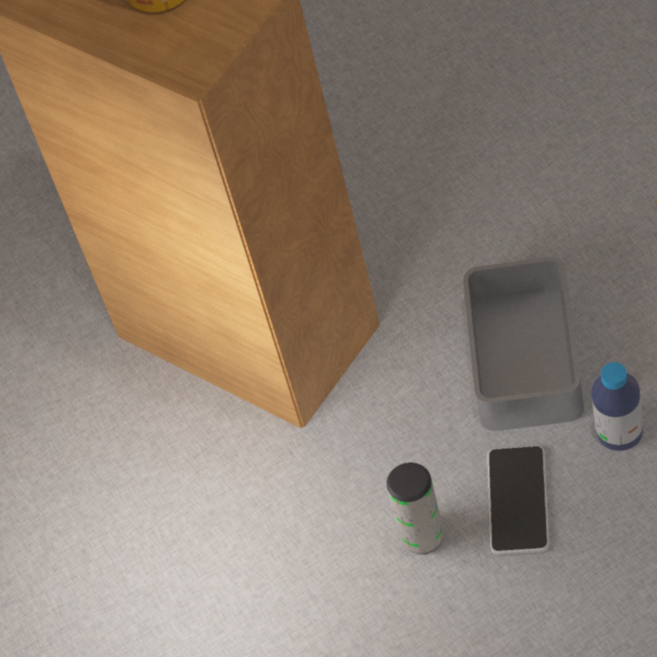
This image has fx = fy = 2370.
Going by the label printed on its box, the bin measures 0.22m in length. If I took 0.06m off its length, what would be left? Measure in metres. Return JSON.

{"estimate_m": 0.16}

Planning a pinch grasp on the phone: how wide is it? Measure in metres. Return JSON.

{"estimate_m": 0.07}

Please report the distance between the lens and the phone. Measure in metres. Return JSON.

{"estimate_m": 2.9}

